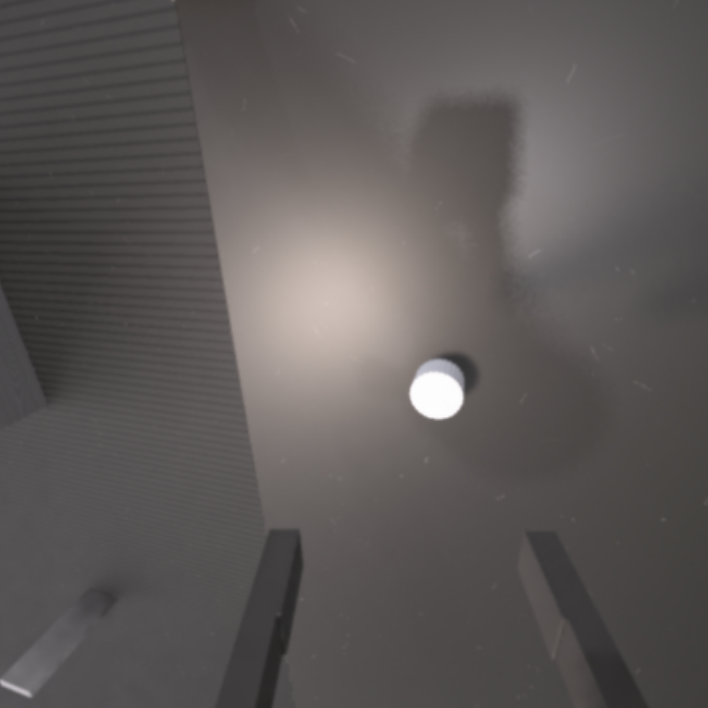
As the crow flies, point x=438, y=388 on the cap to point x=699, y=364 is 13.9cm.
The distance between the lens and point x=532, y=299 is 22.2cm.
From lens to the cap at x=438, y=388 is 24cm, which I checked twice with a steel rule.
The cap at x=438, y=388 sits 24cm from the camera.
